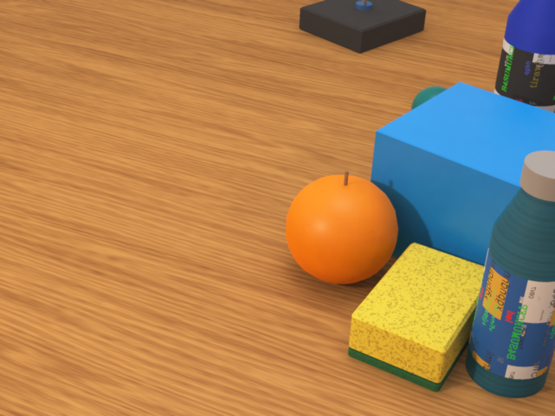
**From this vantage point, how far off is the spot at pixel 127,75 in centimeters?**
85.2 cm

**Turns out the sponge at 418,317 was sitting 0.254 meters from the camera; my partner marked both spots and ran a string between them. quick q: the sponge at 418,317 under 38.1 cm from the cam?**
yes

